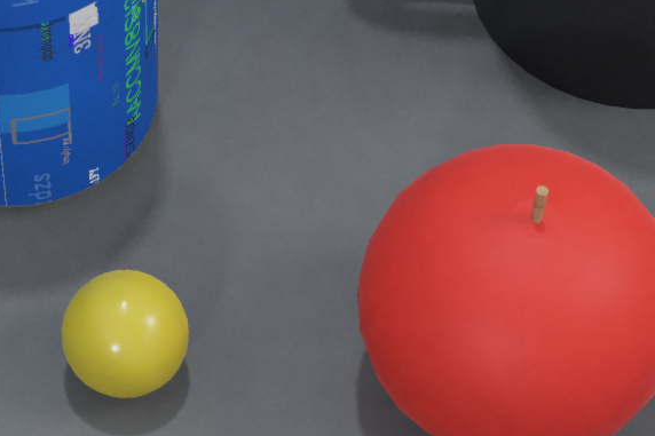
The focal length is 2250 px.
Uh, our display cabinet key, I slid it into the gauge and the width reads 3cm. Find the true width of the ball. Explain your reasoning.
Depth: about 52.0 cm
Opposite edges: (62, 334), (188, 334)
Apparent size = 188 - 62 = 126 px
Physical size = depth * apparent size / focal length = 52.0 * 126 / 2250 = 2.9 cm
